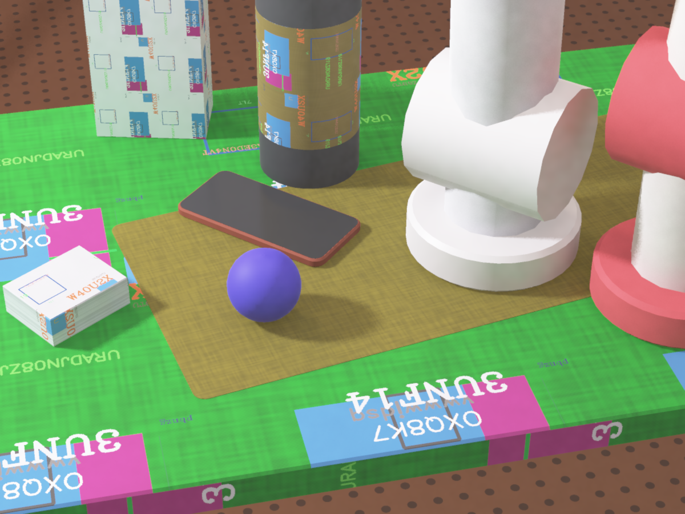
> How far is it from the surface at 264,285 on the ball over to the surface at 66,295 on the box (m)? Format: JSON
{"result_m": 0.152}
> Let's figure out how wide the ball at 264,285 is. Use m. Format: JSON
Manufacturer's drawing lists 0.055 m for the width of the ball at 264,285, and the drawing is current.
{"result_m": 0.055}
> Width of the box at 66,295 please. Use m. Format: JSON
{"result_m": 0.08}
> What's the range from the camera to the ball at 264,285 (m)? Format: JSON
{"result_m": 1.126}
